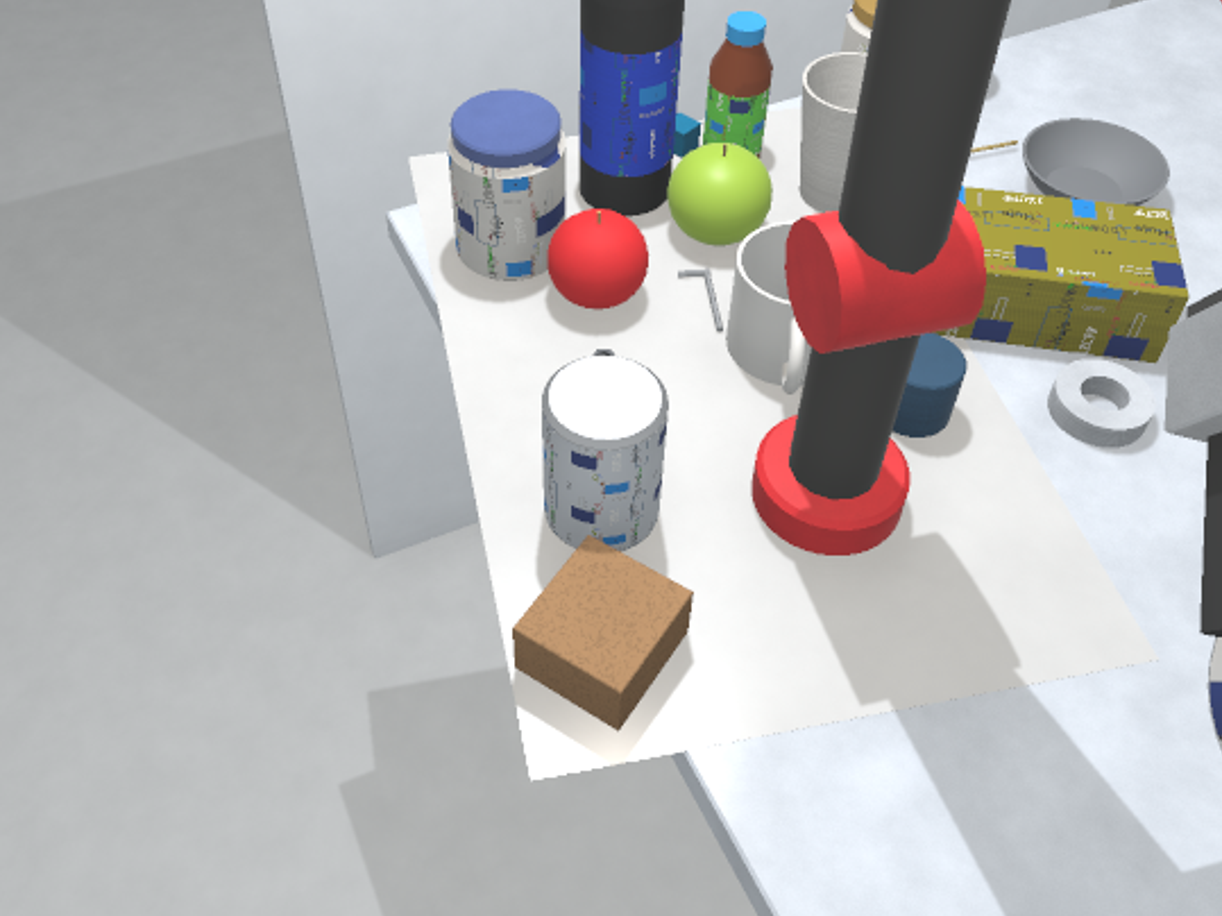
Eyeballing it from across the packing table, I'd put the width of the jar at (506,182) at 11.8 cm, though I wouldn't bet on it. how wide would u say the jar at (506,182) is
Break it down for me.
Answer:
Distance ≈ 89.1 cm
Endpoints: (452, 184), (565, 184)
Span in pixels = 565 - 452 = 113 px
Focal length ≈ 1230 px
True span = distance × span in pixels / focal length = 89.1 × 113 / 1230 = 8.2 cm
